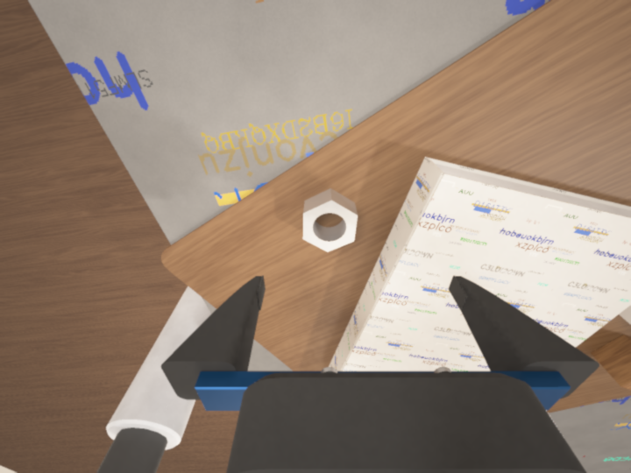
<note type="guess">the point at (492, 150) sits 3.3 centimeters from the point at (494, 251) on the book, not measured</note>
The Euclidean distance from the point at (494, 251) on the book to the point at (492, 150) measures 5.9 centimeters.
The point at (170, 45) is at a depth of 12.9 centimeters.
